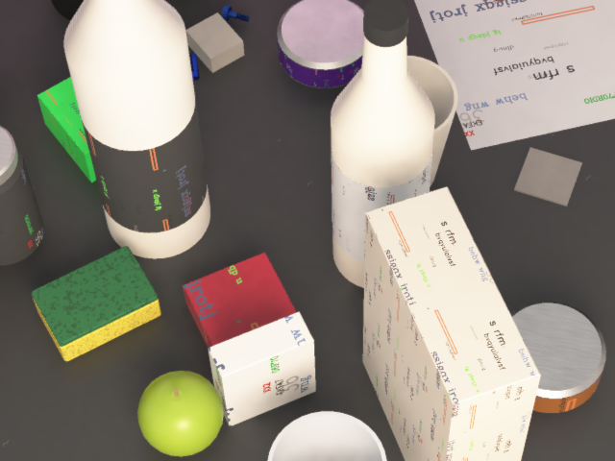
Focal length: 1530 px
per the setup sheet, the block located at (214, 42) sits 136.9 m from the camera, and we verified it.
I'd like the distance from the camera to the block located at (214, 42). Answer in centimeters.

That 136.9 m doesn't fit this picture. I'd estimate 136.9 cm.

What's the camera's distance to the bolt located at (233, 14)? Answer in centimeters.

139.9 cm.

